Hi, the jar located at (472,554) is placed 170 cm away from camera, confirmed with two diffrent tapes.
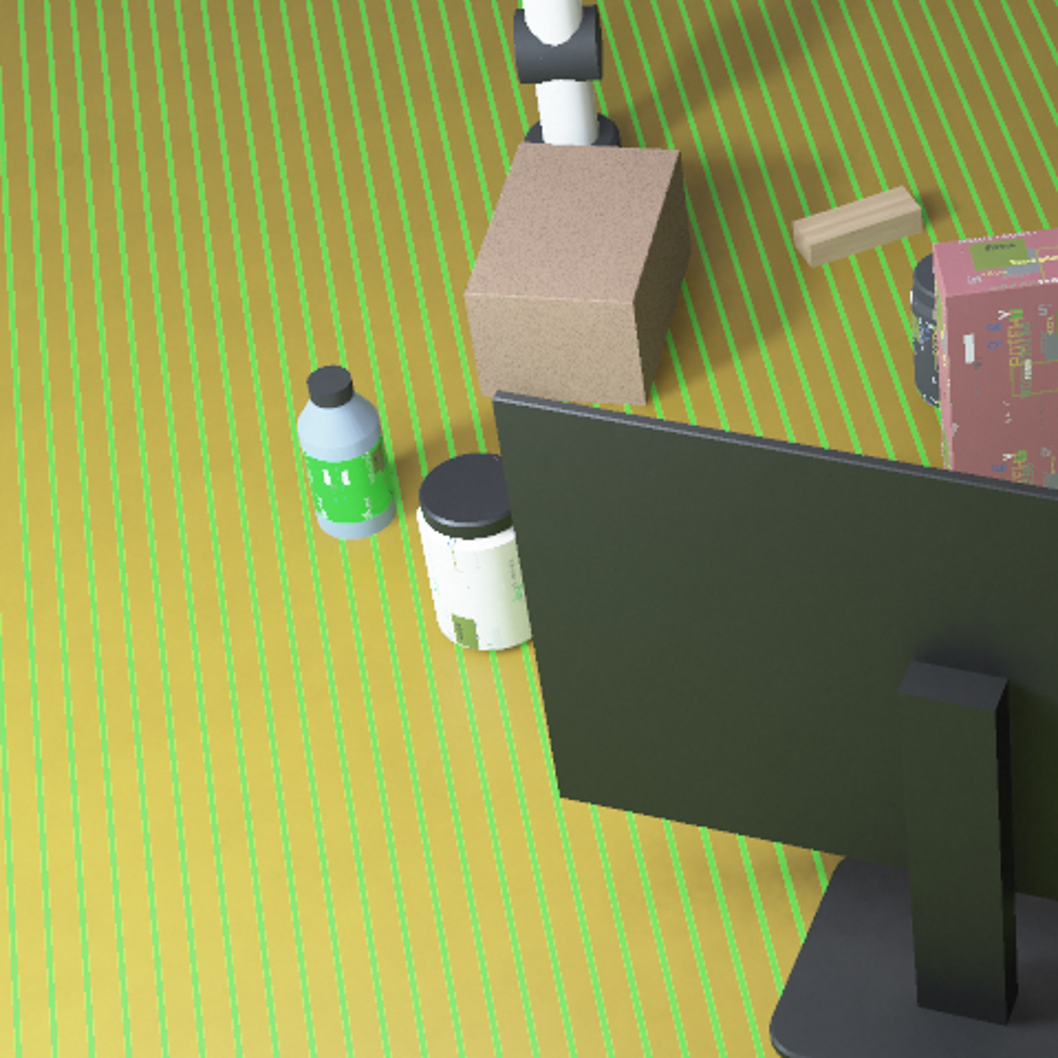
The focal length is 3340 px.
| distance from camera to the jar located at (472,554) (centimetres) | 170 |
